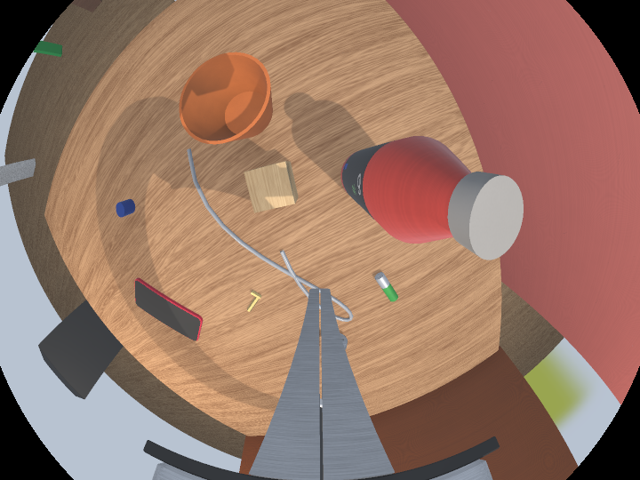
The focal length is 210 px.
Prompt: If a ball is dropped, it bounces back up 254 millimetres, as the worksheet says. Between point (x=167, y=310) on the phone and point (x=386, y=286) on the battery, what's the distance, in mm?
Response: About 372 millimetres.

